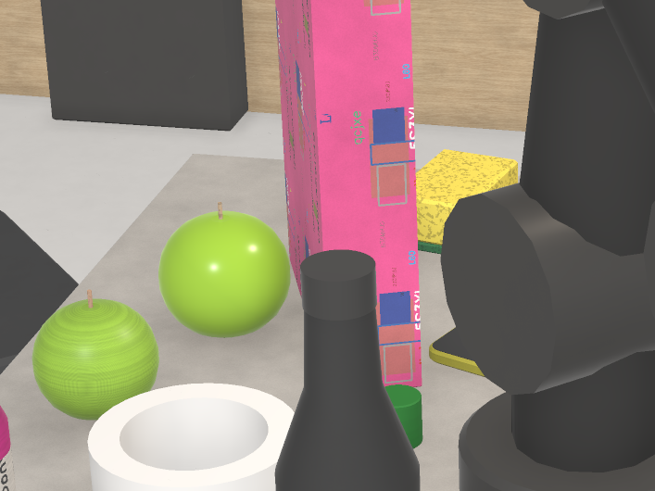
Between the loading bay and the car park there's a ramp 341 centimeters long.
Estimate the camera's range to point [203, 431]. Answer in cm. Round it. ~120 centimeters
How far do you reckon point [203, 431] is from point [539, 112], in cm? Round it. ~27 centimeters
